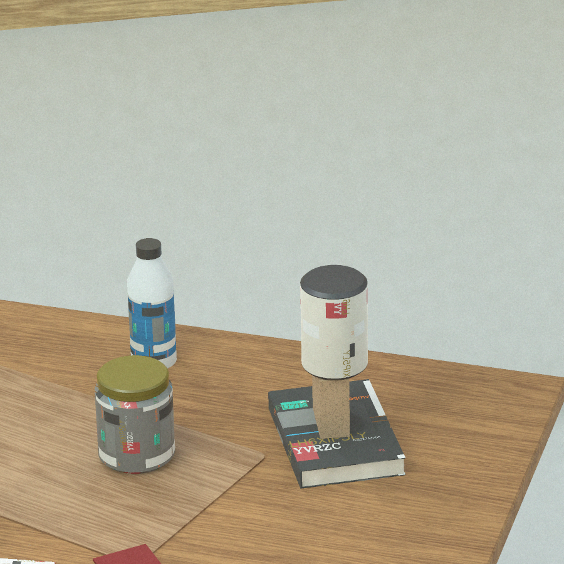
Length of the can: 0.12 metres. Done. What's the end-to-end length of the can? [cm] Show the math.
Actual size = 12.0 cm (from the question)
No estimate is needed, so the answer is 12.0 cm.
